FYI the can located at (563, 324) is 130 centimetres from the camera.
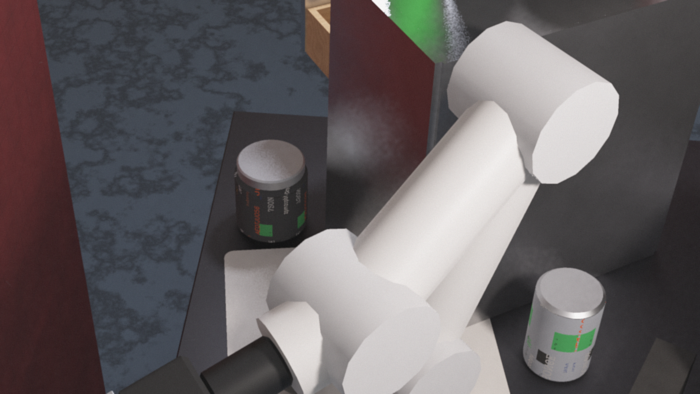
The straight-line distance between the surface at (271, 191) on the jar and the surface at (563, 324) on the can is 42.1 centimetres.
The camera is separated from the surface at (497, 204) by 104.1 centimetres.
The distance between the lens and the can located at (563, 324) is 130 centimetres.
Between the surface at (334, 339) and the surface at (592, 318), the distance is 43.9 centimetres.
